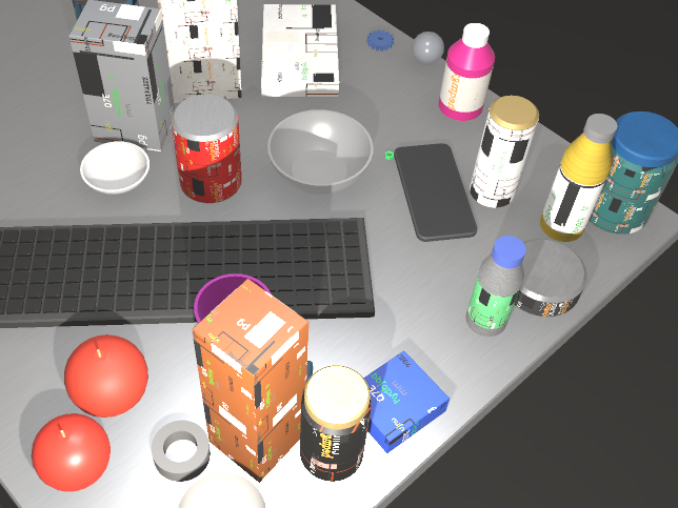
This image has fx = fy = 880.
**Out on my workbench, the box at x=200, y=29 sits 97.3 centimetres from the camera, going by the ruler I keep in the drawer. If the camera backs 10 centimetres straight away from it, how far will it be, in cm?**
That would be 107.3 centimetres.

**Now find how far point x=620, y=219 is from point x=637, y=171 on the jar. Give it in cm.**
Straight line: 7 centimetres.

